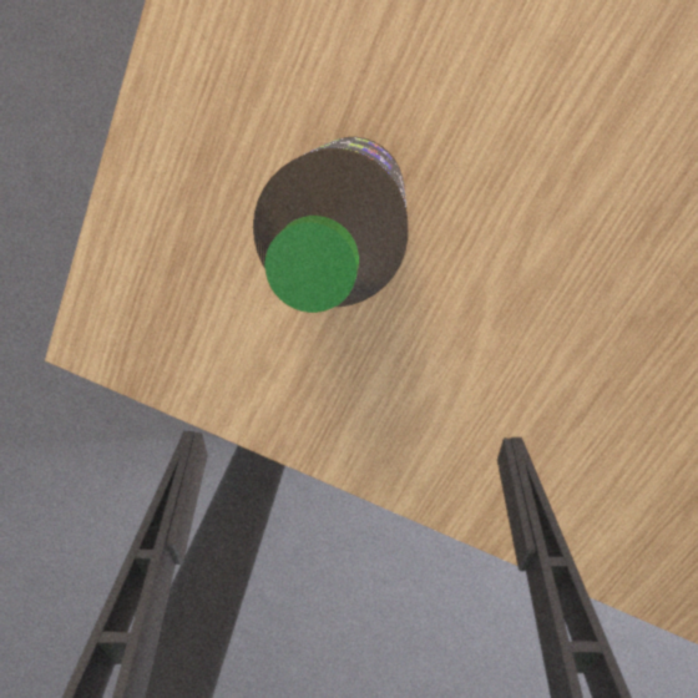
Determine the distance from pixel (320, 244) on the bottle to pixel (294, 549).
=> approx. 120.8 centimetres
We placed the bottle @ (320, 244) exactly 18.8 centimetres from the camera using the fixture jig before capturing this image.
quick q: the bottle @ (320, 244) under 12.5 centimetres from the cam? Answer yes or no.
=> no
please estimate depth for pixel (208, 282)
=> approx. 40.5 centimetres
